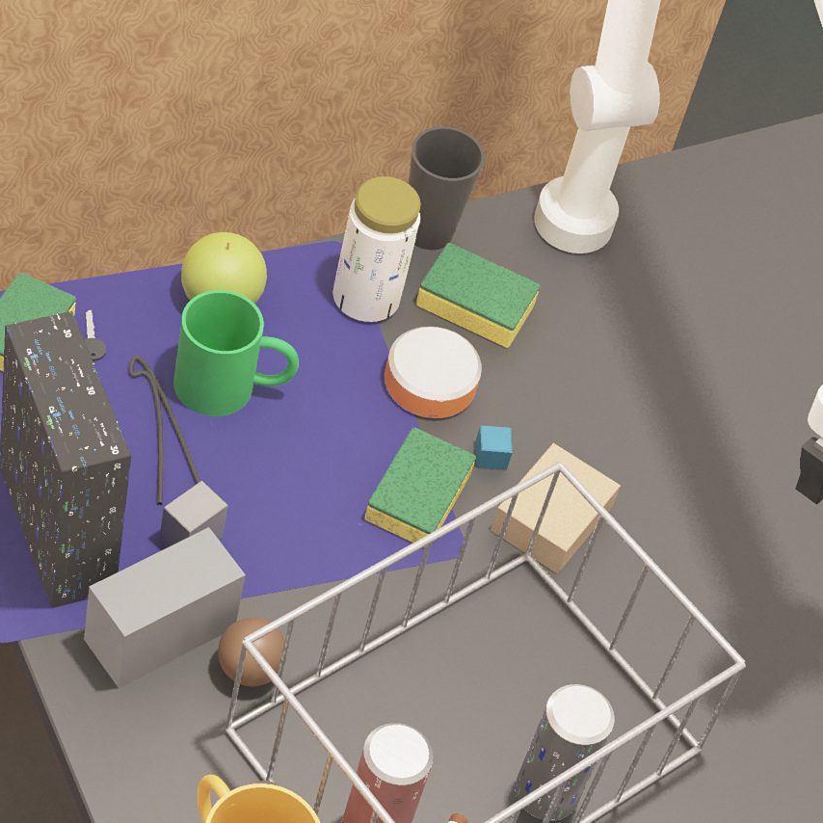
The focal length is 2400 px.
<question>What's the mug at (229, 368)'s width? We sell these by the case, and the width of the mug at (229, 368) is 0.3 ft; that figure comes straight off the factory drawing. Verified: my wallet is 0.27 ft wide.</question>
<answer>0.3 ft</answer>
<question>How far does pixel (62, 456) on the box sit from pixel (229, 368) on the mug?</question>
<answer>0.9 ft</answer>
